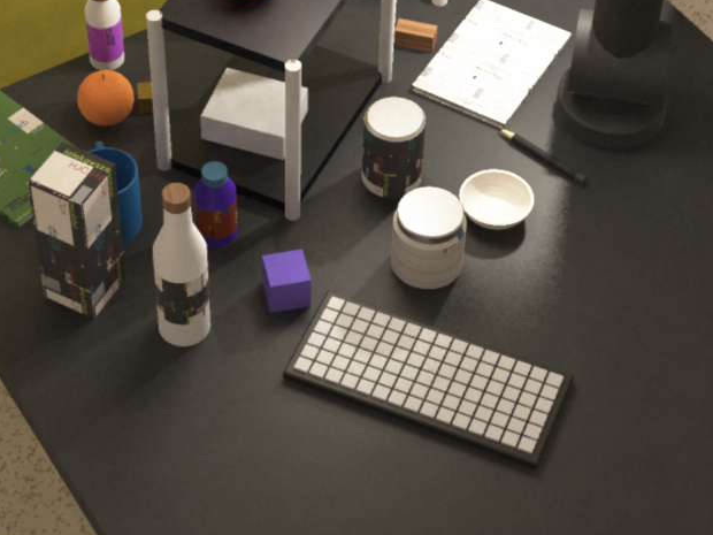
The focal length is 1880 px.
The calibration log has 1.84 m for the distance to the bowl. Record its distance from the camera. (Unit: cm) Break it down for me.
Distance from the camera ≈ 184.0 cm (from the question)
No estimate is needed, so the answer is 184.0 cm.
